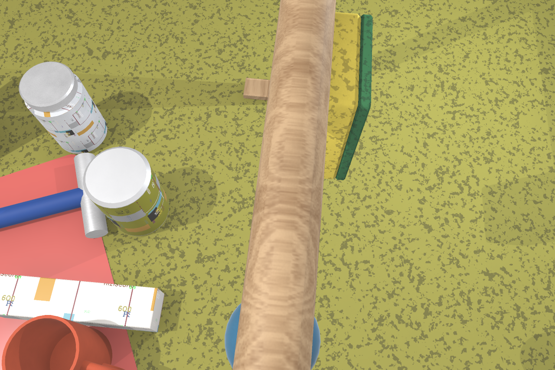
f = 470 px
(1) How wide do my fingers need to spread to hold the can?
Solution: Around 72 mm.
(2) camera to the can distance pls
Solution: Around 509 mm.
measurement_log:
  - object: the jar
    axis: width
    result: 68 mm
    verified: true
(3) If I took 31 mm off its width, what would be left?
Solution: 37 mm.
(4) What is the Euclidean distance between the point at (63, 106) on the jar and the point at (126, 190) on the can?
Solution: Around 136 mm.
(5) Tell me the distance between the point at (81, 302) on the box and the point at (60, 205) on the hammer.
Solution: Around 134 mm.
